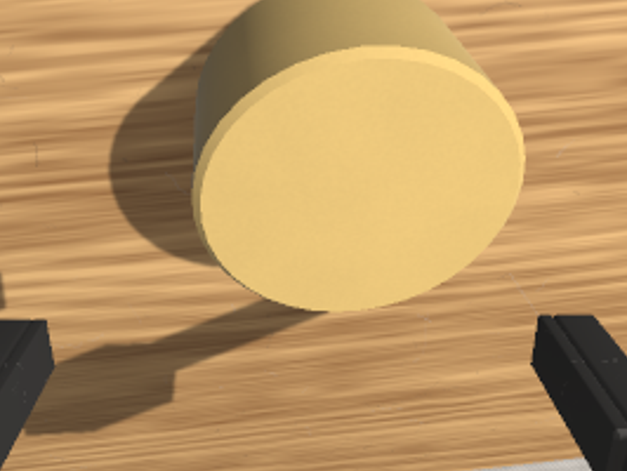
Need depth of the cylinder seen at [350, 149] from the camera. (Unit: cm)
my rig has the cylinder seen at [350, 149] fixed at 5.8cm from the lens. 5.8cm
